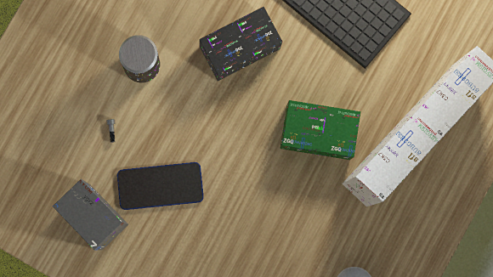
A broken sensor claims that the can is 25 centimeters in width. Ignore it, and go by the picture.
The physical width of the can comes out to 6 centimeters.
